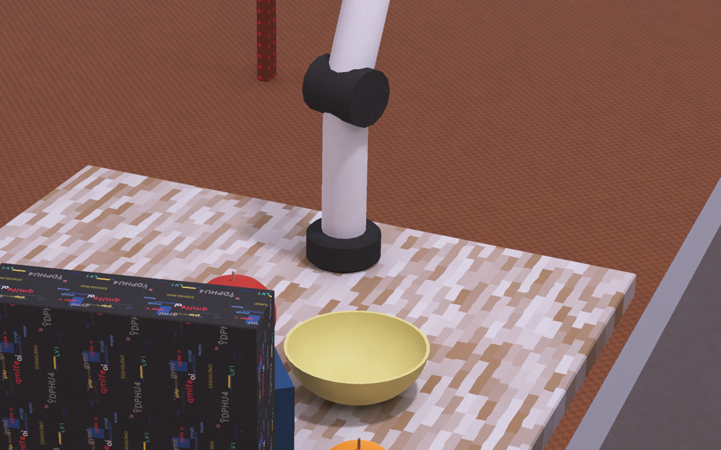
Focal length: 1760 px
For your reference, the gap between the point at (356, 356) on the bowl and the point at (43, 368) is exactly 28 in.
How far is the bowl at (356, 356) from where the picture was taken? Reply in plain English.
86 in from the camera.
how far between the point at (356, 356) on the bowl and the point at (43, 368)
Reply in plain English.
28 in
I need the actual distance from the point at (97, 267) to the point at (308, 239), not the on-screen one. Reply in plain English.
I get 11 in.
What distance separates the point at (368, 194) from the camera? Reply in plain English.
185 in from the camera.
